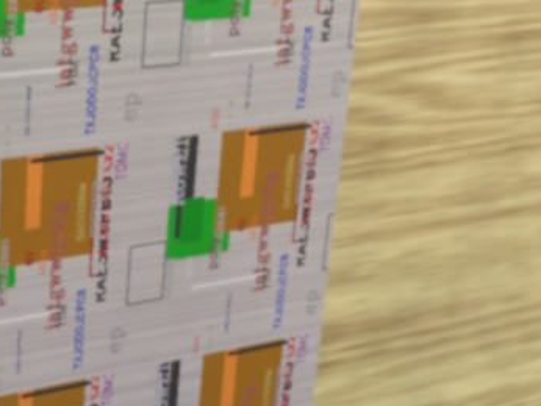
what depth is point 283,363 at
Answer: 16.7 inches
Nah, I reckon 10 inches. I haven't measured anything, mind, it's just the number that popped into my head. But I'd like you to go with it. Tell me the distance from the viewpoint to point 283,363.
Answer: 16.7 inches
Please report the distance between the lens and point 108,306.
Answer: 15.2 inches
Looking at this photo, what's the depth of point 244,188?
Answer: 15.7 inches
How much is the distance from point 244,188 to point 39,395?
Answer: 2.8 inches
